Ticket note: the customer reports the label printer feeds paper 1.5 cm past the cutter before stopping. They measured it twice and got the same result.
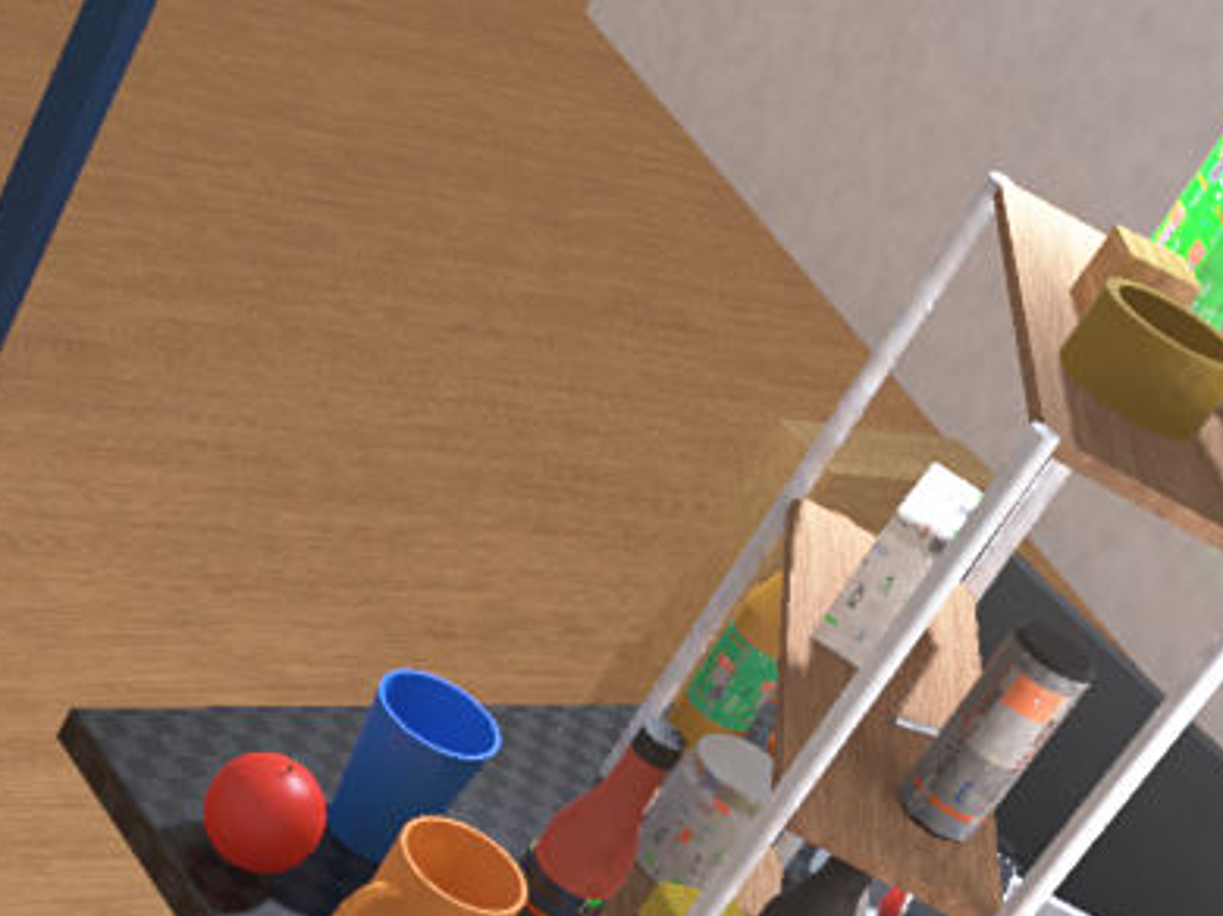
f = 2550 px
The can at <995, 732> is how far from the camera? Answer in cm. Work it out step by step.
Real span ≈ 5.1 cm
Edges: (959, 706), (1030, 759)
Span in the image = √((1030 − 959)² + (759 − 706)²) = 89 px
Depth = focal length × real span ÷ span in the image = 2550 × 5.1 ÷ 89 = 146.1 cm
